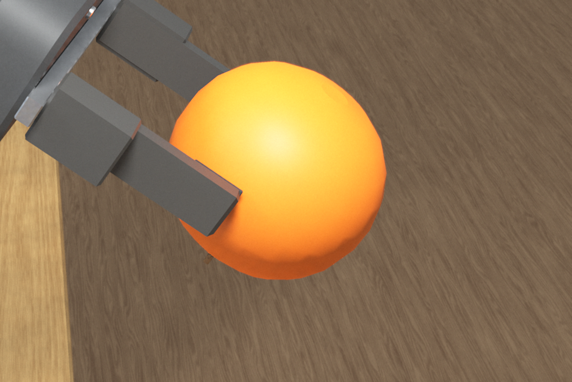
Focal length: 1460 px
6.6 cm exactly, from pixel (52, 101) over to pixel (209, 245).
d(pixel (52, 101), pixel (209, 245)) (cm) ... 6.6
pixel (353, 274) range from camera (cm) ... 227.4
